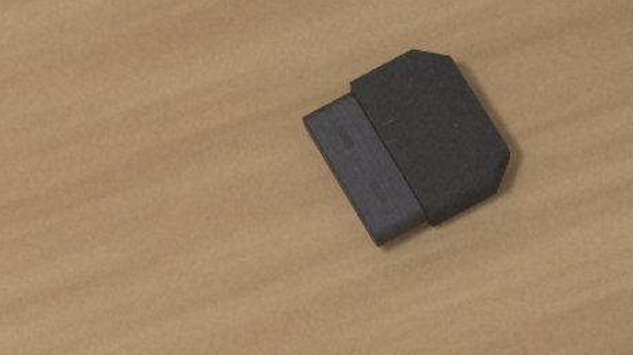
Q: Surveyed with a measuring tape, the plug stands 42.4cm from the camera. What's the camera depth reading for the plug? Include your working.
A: Distance ≈ 42.4 cm, as given
So the depth is 42.4 cm.
